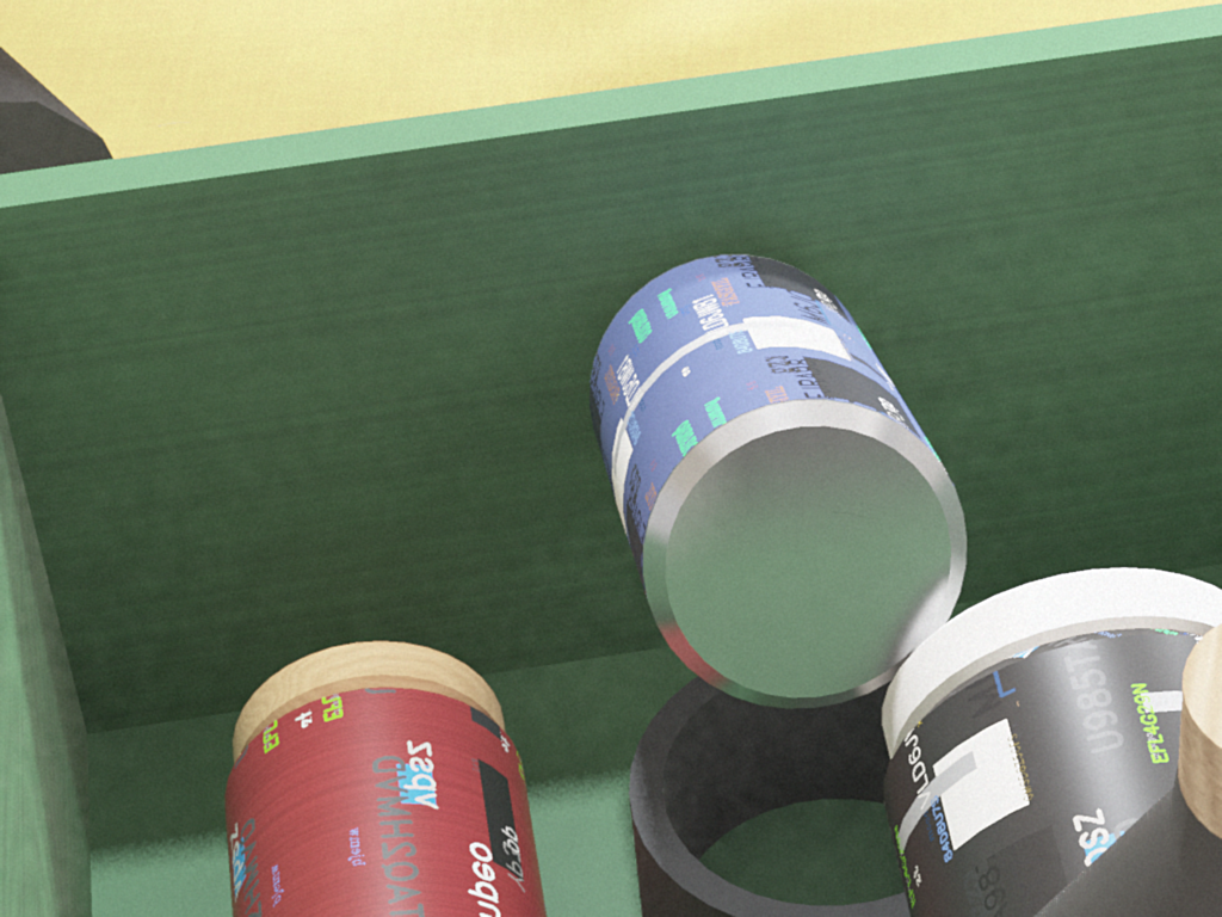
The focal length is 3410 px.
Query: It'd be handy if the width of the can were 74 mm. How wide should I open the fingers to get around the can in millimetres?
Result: Roughly 65 mm
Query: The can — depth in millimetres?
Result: Roughly 676 mm
